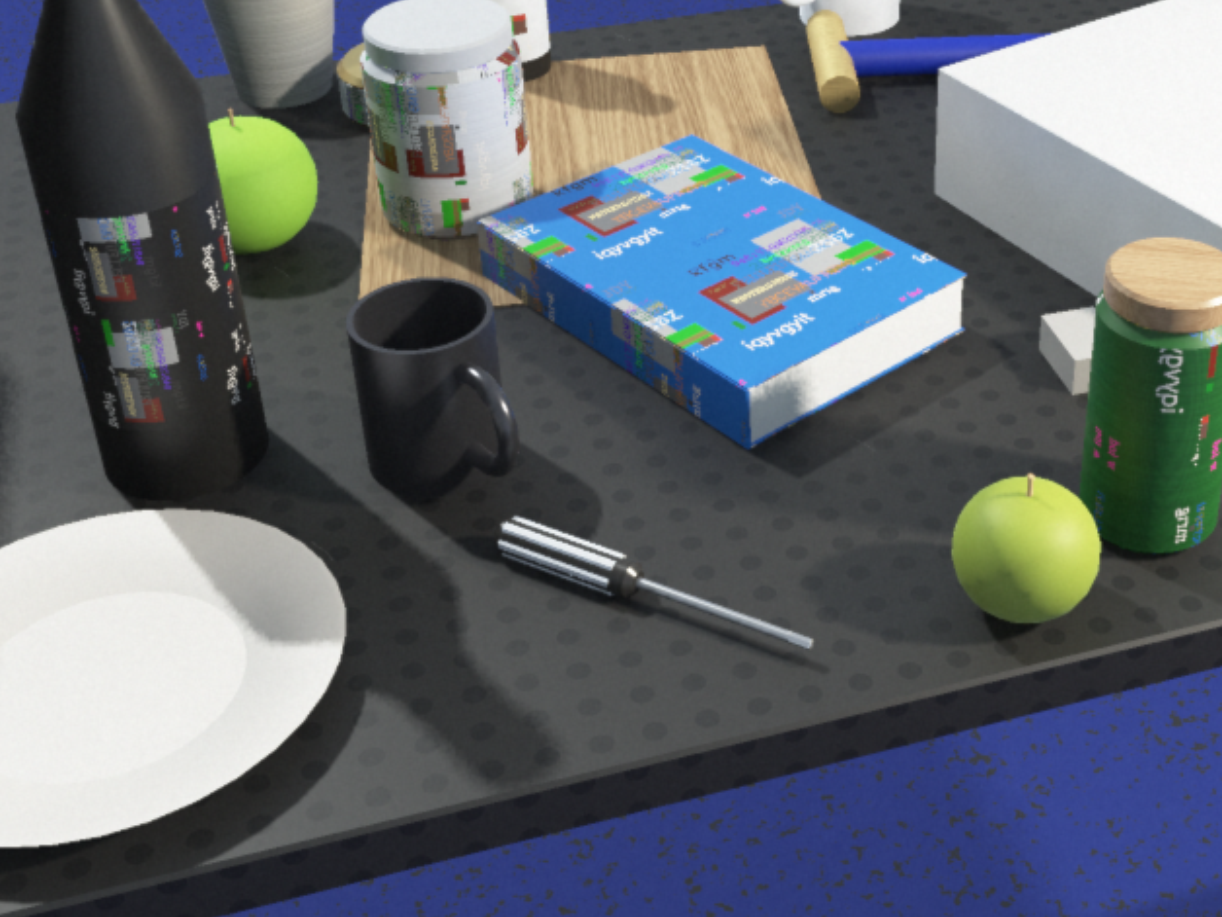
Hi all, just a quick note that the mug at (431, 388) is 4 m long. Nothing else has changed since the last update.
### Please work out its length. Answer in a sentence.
Roughly 4 inches. The 4 m figure must have the wrong number or unit.

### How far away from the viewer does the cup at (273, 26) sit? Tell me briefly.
Maybe 46 inches.

